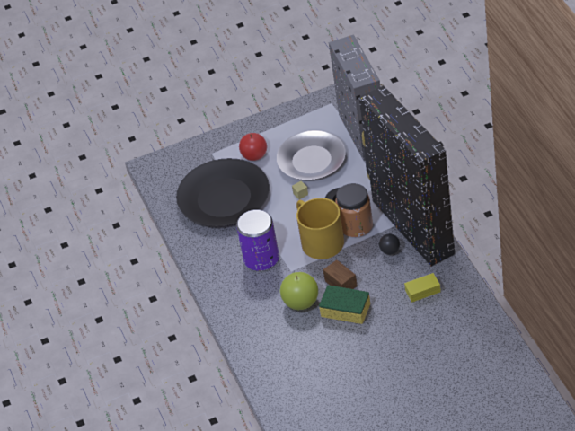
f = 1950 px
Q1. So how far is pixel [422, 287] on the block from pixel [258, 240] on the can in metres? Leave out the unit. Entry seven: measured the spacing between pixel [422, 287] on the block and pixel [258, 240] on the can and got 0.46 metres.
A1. 0.46

